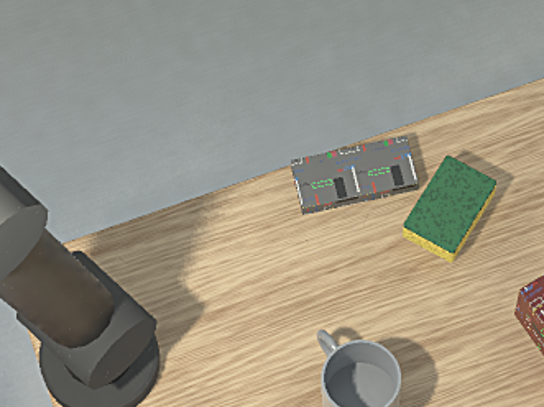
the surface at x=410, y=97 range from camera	3.61 meters
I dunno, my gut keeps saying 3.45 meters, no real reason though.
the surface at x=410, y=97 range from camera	3.61 meters
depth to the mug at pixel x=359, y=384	2.51 meters
